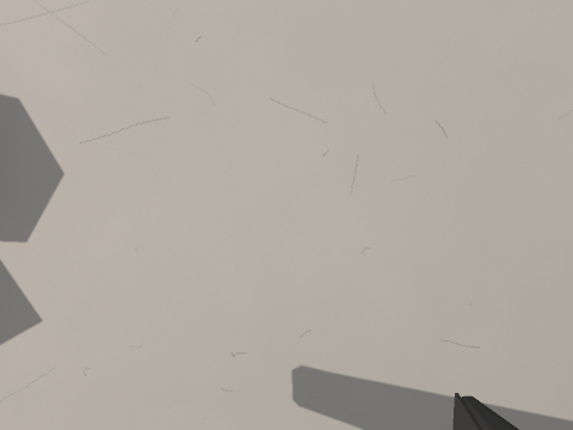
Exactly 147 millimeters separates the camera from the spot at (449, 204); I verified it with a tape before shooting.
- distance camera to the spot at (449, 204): 147 millimeters.
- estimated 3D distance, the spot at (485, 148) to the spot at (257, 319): 64 millimeters.
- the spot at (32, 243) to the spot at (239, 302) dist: 50 millimeters.
